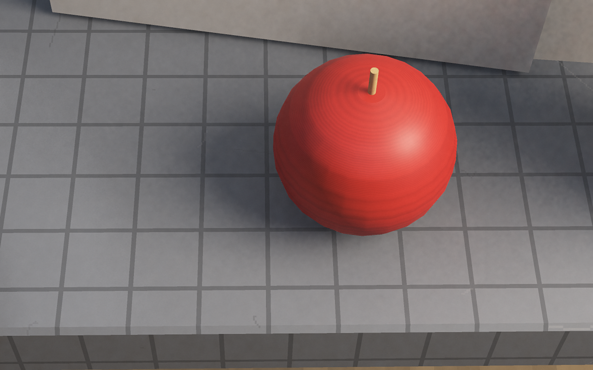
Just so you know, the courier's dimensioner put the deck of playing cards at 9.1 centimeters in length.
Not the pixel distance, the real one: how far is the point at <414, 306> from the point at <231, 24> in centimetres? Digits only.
13.1
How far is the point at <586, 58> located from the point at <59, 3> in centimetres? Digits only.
20.2
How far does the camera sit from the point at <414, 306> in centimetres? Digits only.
36.3
